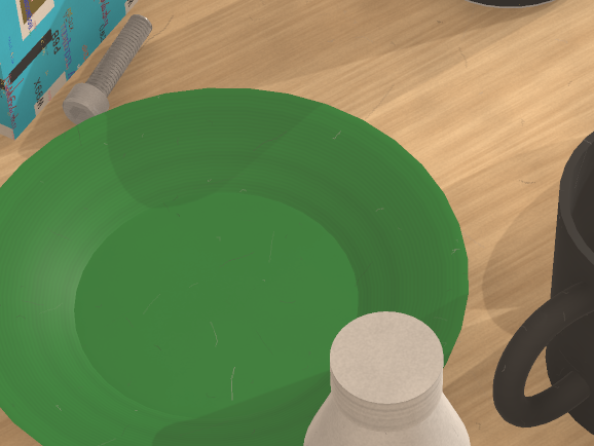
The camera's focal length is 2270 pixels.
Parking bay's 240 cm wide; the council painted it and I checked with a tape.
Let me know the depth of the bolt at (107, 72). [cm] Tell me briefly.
85 cm or so.
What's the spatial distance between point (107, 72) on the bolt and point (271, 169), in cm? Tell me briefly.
Roughly 8 cm.
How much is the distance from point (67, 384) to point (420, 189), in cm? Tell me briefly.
Around 14 cm.
